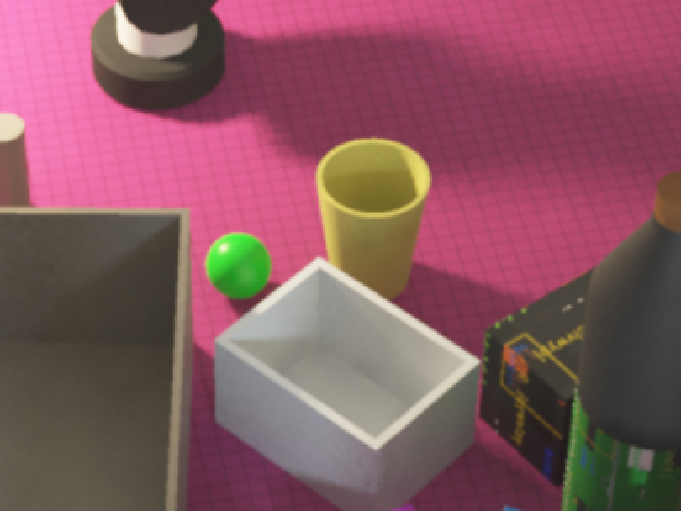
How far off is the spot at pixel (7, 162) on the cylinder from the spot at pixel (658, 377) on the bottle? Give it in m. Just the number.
0.53
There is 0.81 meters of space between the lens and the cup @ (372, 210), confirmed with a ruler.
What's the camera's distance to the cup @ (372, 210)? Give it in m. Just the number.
0.81
